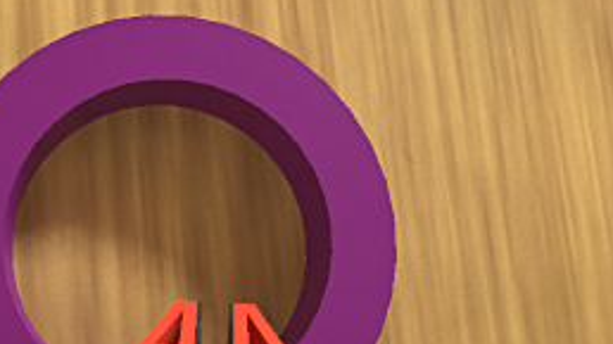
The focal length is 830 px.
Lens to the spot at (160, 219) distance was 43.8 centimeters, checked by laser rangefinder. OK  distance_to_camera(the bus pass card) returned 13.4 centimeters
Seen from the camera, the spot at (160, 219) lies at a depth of 43.8 centimeters.
